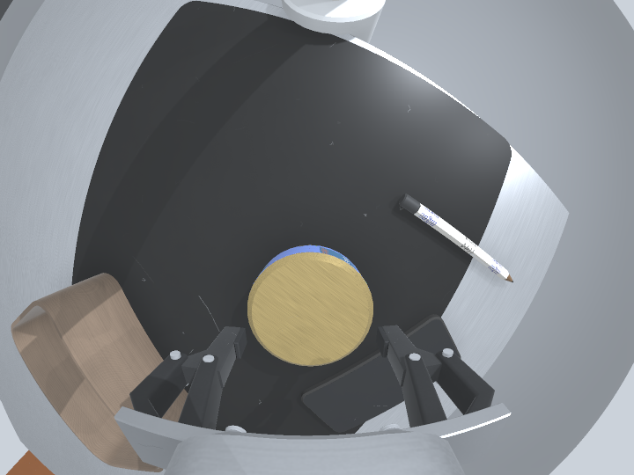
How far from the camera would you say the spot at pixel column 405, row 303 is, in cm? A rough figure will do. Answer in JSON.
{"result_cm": 20}
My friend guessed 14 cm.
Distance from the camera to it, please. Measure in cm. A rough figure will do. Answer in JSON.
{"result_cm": 20}
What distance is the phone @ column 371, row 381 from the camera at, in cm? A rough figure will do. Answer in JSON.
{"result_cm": 20}
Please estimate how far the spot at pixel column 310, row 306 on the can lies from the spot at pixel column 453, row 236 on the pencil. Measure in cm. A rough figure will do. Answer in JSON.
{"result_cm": 12}
